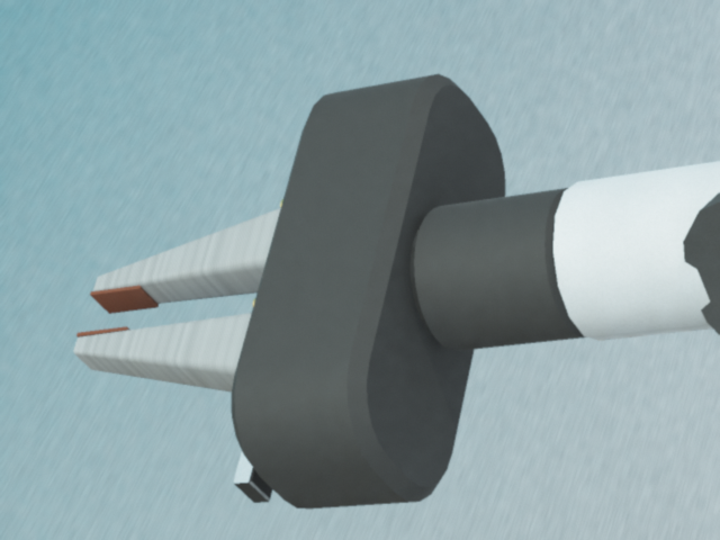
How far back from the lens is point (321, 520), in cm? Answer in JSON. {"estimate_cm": 211.3}
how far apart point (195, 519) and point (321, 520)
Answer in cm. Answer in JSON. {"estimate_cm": 12.4}
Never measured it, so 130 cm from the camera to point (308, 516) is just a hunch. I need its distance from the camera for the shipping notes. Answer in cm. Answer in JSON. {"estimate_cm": 211.6}
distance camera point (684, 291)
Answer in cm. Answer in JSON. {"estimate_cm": 54.3}
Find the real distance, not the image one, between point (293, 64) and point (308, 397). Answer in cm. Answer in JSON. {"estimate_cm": 207.1}
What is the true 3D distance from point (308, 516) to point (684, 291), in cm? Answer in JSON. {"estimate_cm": 159.6}
